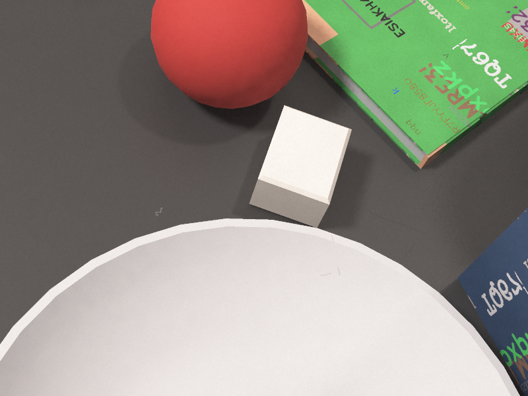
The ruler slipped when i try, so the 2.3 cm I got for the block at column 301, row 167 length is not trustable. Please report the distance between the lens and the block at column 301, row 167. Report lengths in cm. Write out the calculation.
Actual size ≈ 4.1 cm
Opposite edges: (284, 216), (319, 118)
Apparent size = √((319 - 284)² + (216 - 118)²) = 104 px
Focal length ≈ 810 px
Distance from the camera = focal length · actual size / apparent size = 810 · 4.1 / 104 = 31.9 cm
